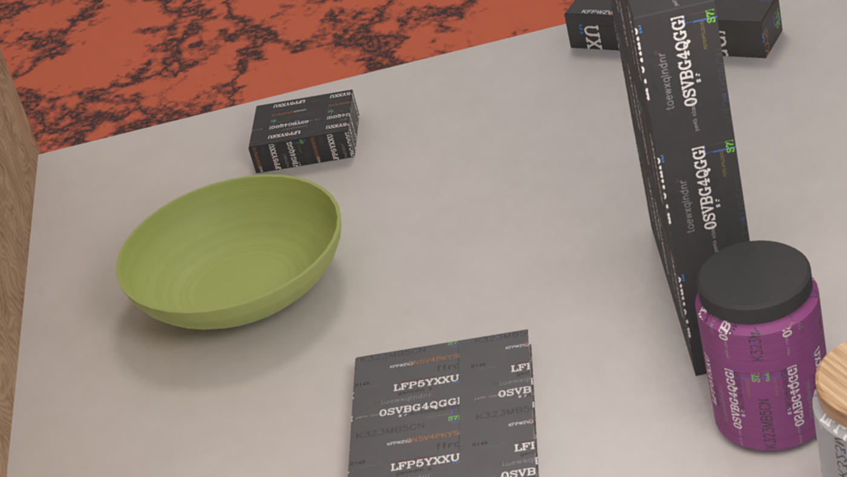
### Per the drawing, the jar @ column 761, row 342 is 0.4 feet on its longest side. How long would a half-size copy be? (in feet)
0.2 feet

